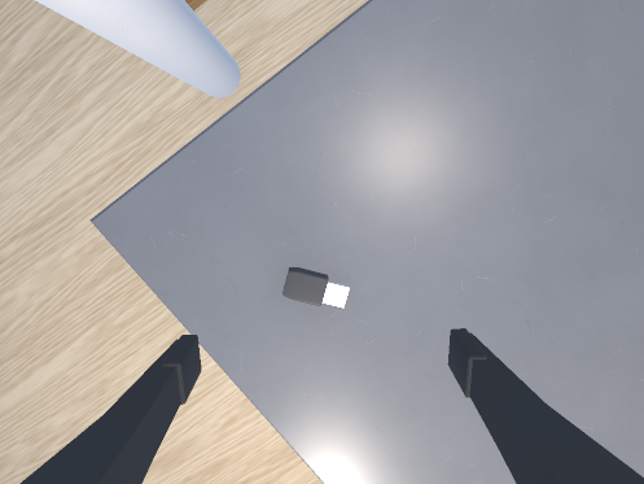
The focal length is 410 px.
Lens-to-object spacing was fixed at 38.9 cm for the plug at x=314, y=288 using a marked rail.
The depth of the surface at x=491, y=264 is 40.4 cm.
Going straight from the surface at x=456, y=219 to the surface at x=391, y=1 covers 20.2 cm.
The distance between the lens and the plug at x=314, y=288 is 38.9 cm.
